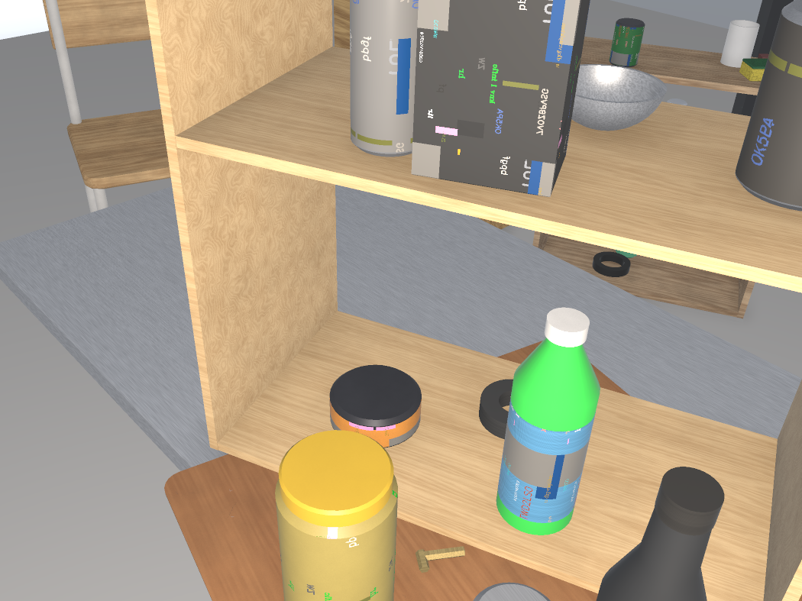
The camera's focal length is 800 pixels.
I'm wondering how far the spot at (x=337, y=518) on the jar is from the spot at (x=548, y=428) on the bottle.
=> 7 in
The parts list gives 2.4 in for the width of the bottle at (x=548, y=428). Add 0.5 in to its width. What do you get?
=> 2.9 in
